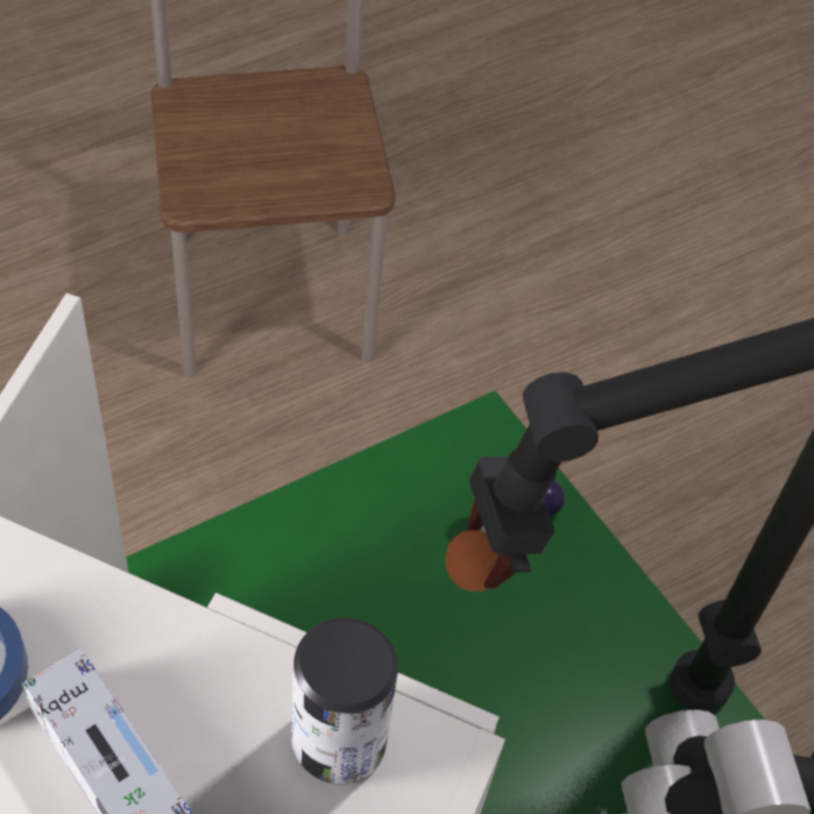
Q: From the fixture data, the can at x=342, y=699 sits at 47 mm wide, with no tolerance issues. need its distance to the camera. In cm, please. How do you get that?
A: Physical size ~ 4.7 cm (from the question)
Edges: (292, 699), (392, 702)
Size in the image = sqrt((392 - 292)**2 + (702 - 699)**2) = 100 px
Focal length ~ 1340 px
Distance from the camera = focal length * physical size / size in the image = 1340 * 4.7 / 100 = 63.0 cm
